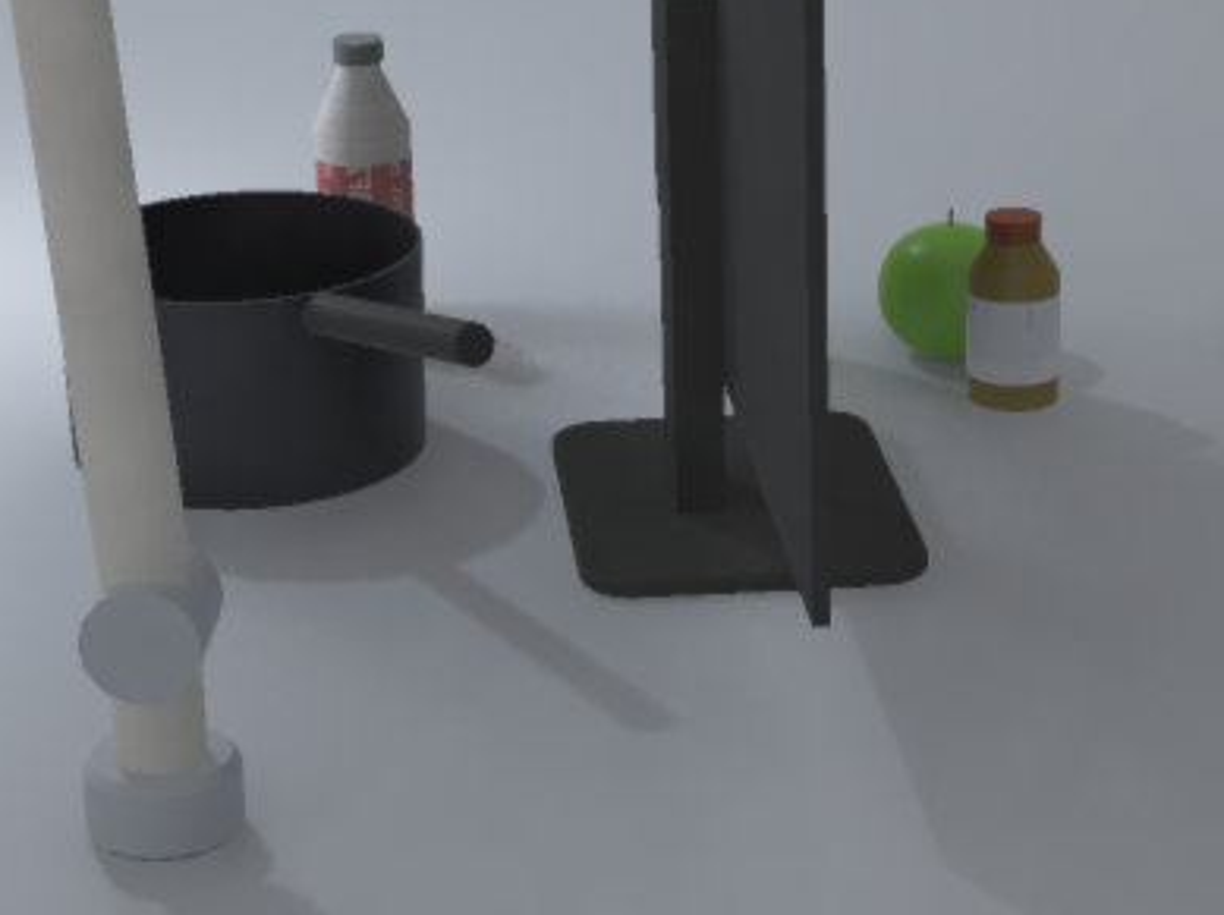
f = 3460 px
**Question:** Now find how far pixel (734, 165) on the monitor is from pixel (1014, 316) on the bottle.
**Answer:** 30 centimetres

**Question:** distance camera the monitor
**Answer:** 165 centimetres

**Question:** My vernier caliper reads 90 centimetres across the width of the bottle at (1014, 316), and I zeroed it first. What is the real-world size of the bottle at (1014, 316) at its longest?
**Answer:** 11 centimetres

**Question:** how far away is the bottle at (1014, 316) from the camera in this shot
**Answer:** 186 centimetres

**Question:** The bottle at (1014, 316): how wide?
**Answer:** I think there's been a mix-up: it looks like 5 centimetres, not 90 centimetres.

